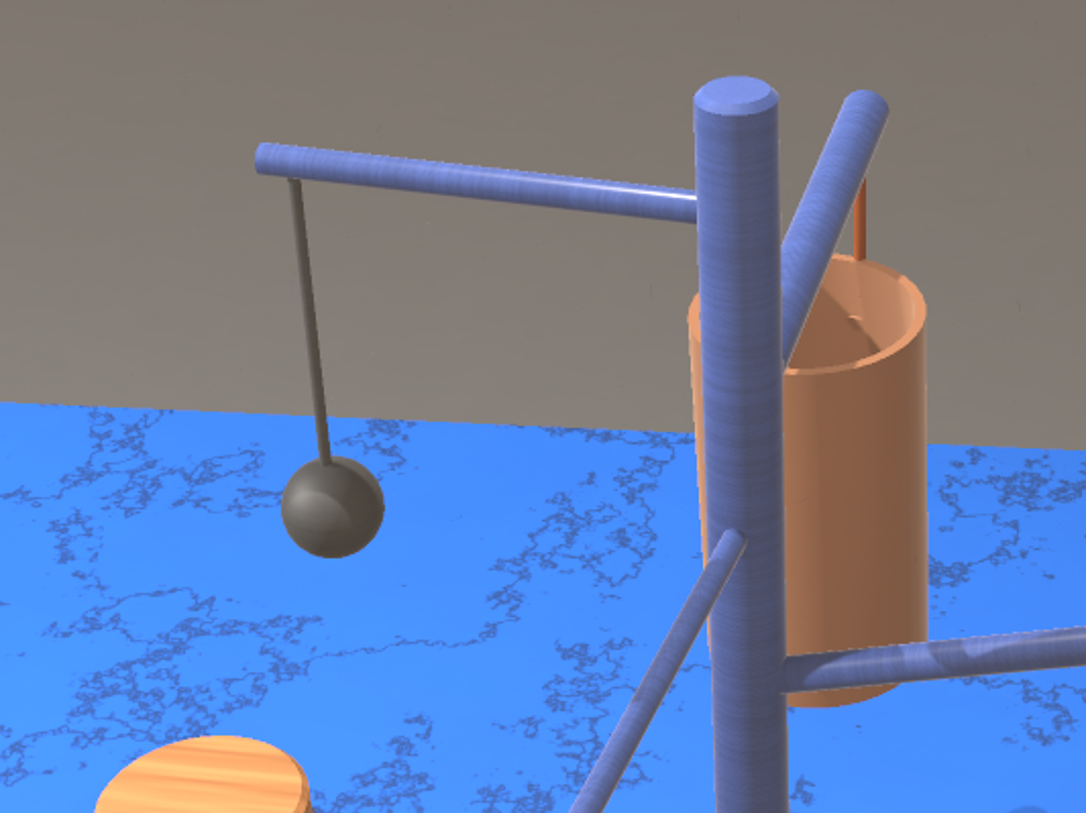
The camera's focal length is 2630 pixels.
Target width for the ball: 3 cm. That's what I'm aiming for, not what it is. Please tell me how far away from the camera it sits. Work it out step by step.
Physical span ≈ 2.6 cm
Edge pixels: (282, 507), (384, 507)
Span in pixels = 384 - 282 = 102 px
Distance = focal length · physical span / span in pixels = 2630 · 2.6 / 102 = 67.0 cm
